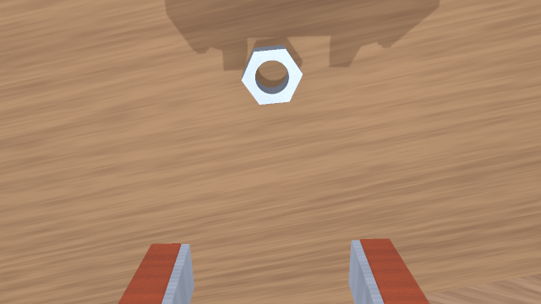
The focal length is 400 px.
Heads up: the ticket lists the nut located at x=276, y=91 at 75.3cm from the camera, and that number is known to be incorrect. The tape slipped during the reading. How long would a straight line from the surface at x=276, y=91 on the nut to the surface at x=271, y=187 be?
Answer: Roughly 5.9cm.
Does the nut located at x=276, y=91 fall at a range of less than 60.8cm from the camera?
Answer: yes
